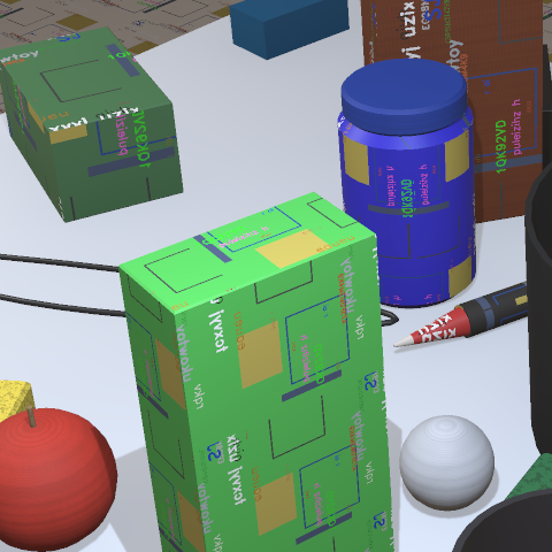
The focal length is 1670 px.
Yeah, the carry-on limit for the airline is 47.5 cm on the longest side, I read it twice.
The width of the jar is 6.9 cm.
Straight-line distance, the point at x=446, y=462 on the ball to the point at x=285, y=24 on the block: 52.5 cm.
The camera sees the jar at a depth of 84.6 cm.
